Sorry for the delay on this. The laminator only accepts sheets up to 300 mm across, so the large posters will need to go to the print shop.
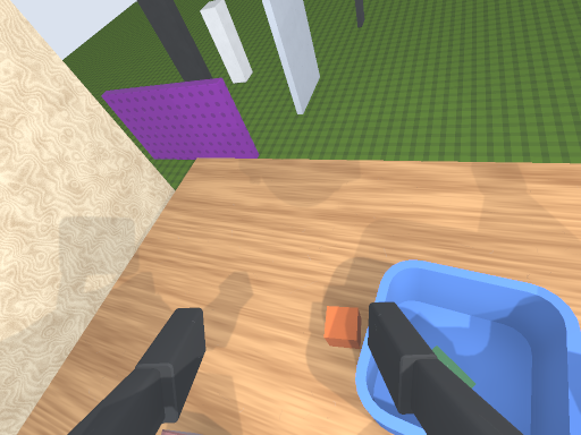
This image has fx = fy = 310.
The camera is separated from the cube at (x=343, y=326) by 261 mm.
